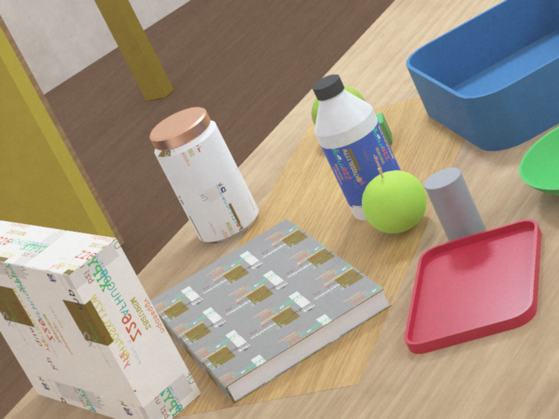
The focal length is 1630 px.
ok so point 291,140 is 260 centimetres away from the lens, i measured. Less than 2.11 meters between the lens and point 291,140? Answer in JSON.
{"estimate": false}

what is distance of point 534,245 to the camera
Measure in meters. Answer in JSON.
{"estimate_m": 1.94}

